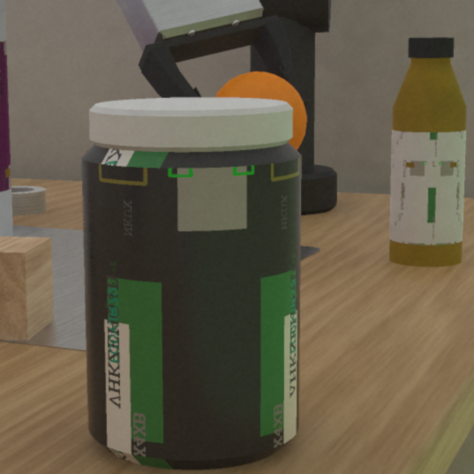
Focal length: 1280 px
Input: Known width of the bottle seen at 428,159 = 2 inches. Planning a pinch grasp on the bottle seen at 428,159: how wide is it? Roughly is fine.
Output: 2 inches
